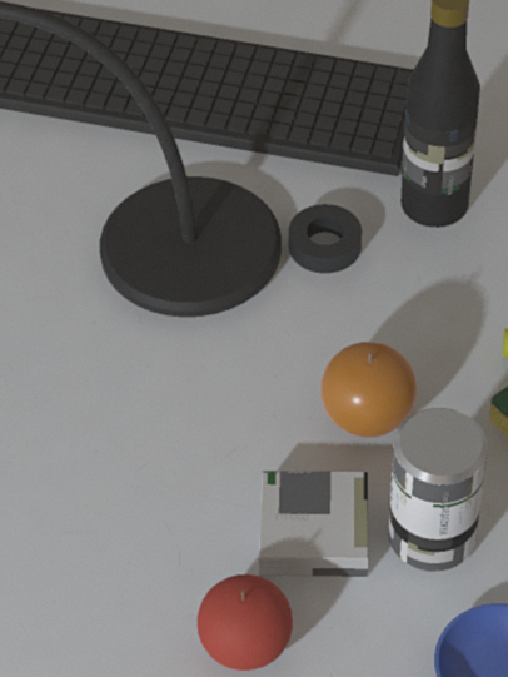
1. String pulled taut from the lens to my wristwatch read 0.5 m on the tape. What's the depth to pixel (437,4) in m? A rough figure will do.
Roughly 1.4 m.
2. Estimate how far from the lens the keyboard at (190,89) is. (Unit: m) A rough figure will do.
Roughly 1.7 m.
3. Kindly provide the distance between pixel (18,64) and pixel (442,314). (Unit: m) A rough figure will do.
Roughly 0.5 m.
